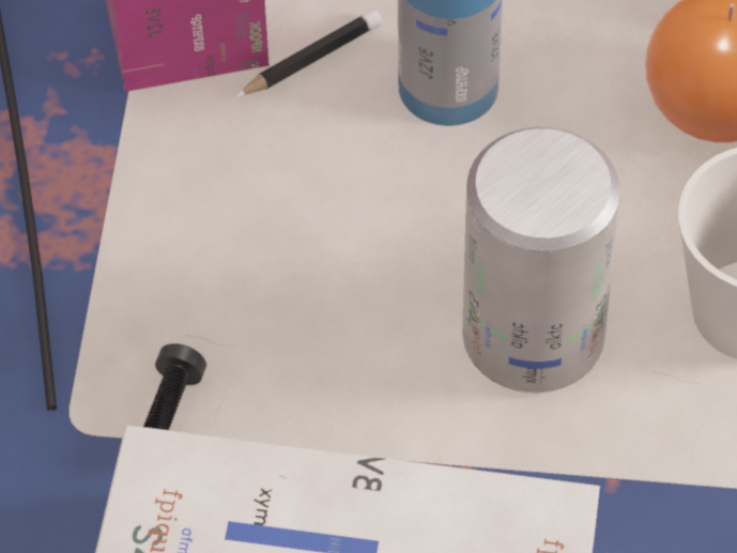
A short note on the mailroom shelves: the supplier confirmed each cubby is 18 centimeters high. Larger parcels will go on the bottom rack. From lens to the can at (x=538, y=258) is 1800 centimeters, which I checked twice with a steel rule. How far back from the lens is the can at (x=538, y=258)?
1800 centimeters can't be right. It looks like about 121.1 centimeters.
